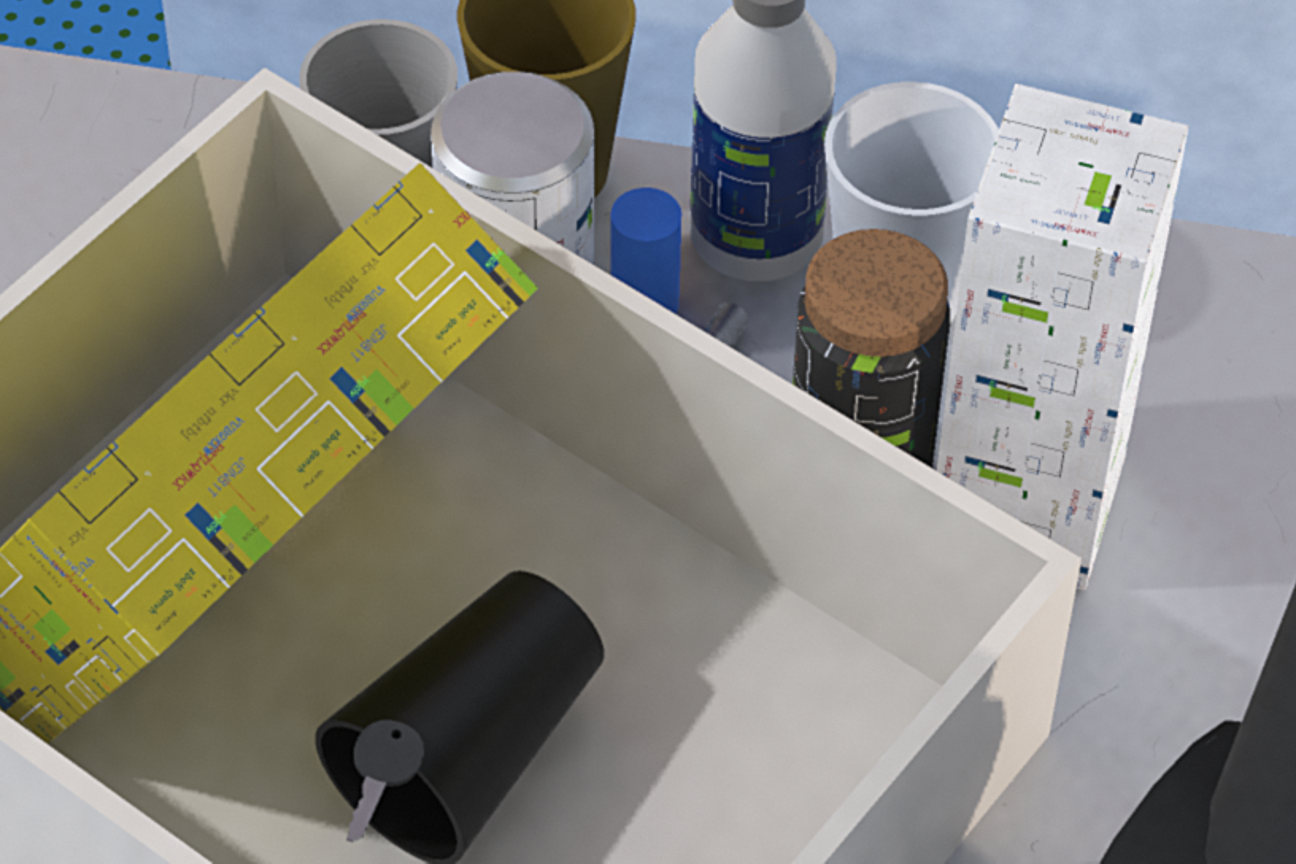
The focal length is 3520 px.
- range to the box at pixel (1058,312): 4.3 feet.
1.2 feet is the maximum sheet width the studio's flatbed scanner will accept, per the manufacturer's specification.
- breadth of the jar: 0.2 feet.
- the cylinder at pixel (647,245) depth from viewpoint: 4.8 feet.
